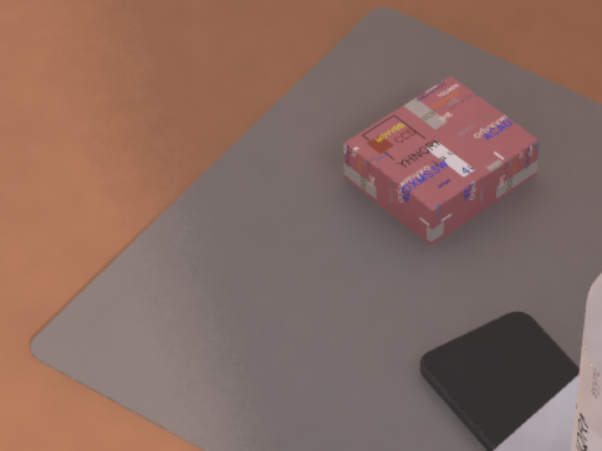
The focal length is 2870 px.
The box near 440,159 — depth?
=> 1.59 m
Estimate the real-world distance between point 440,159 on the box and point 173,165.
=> 0.16 m
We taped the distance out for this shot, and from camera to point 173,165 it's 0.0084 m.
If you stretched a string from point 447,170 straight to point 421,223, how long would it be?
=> 0.03 m
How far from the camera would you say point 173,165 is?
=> It looks closer to 1.64 m, so I'd double-check that 0.0084 m.
